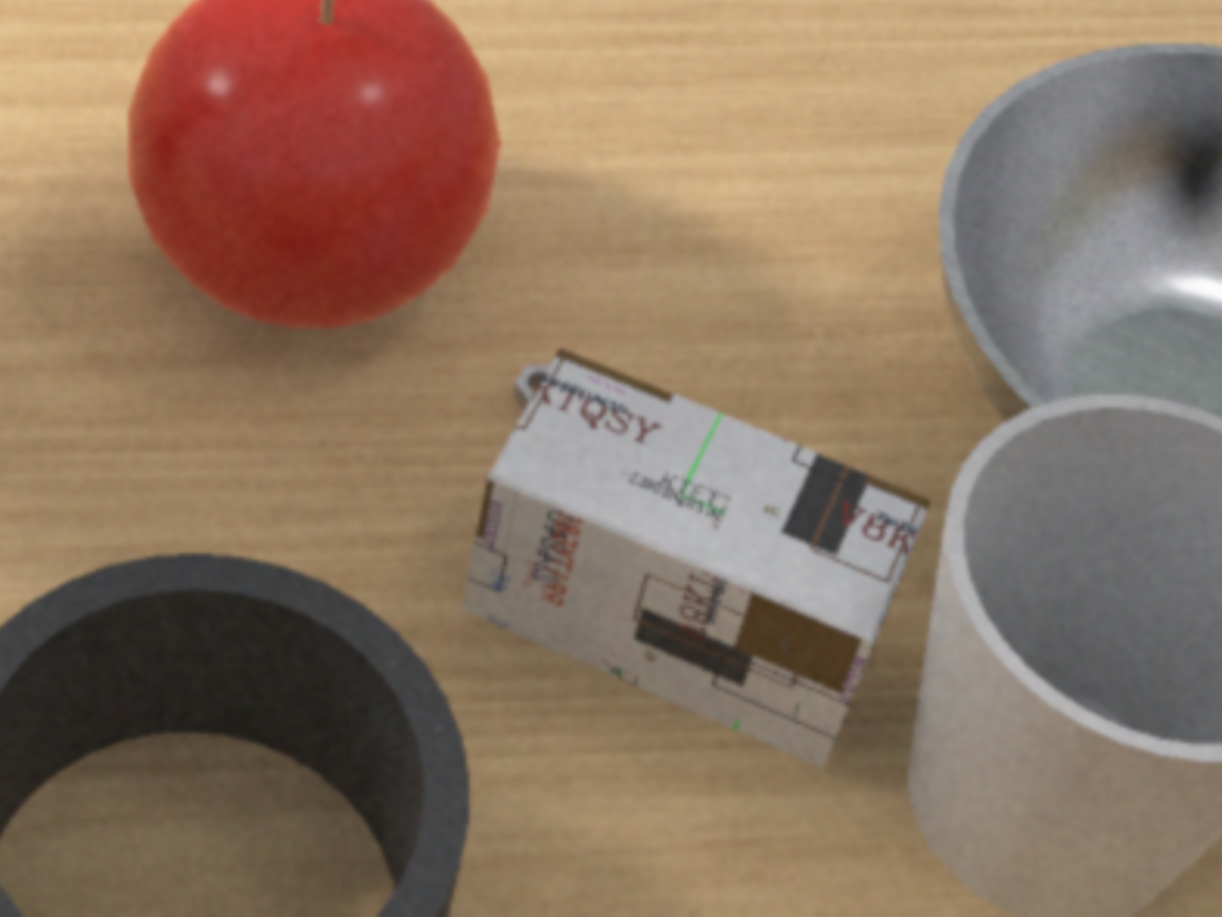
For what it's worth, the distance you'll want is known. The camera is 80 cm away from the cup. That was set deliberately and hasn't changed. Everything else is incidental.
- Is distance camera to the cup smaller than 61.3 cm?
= No.
